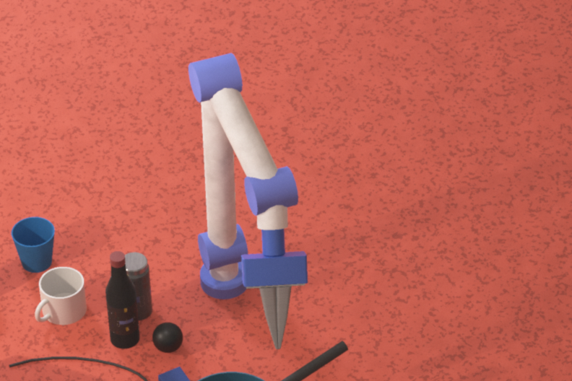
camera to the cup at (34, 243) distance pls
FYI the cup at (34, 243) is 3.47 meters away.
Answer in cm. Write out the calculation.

Distance = 347.0 cm (your figure)
No estimate is needed, so the answer is 347.0 cm.
